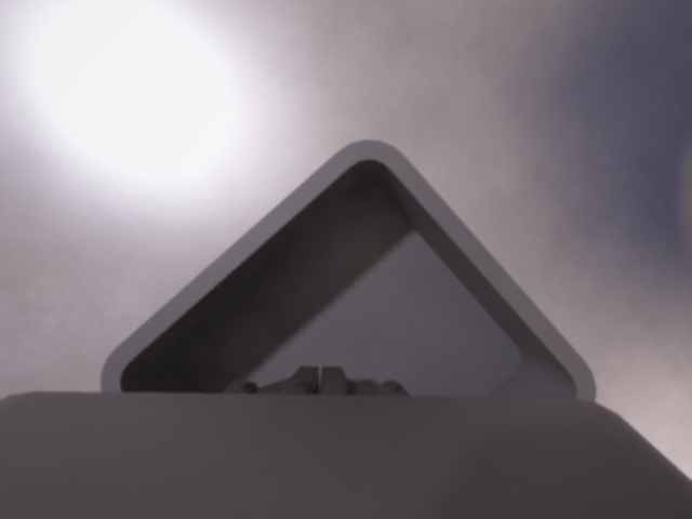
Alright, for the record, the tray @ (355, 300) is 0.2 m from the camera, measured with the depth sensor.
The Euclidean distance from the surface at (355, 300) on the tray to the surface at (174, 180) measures 0.1 m.
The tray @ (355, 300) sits 0.2 m from the camera.
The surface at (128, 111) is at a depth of 0.2 m.
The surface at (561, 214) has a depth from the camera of 0.2 m.
